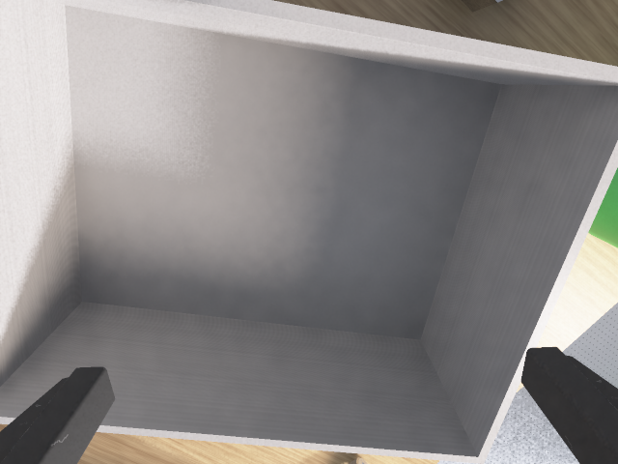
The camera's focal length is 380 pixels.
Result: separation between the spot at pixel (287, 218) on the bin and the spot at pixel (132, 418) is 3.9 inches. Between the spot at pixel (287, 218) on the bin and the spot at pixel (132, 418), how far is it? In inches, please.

3.9 inches

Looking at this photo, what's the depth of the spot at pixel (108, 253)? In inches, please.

7.2 inches

